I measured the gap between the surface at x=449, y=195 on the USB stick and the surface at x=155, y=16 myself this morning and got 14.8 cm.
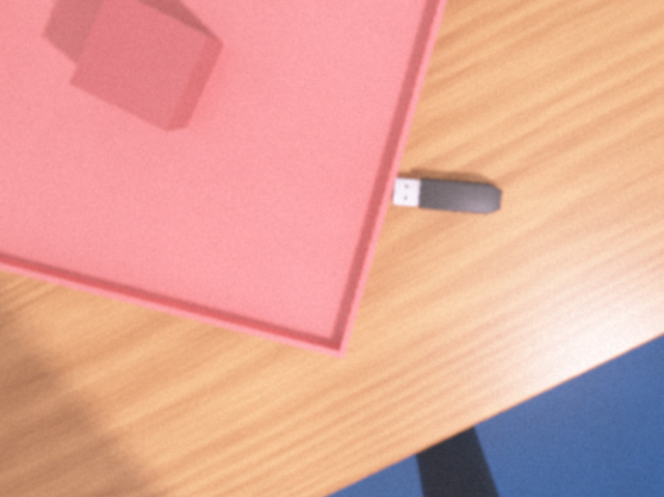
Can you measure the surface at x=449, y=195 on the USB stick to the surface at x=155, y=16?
14.8 cm

